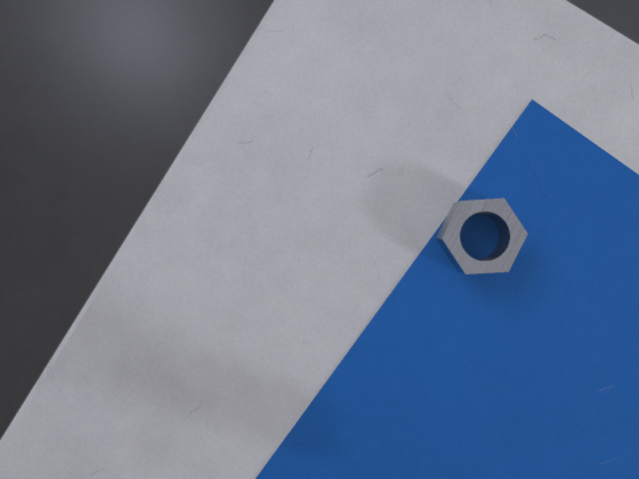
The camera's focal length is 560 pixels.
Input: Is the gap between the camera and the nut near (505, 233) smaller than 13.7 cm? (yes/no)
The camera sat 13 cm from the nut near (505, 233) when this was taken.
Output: Yes
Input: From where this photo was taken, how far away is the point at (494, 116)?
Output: Approximately 13.6 cm
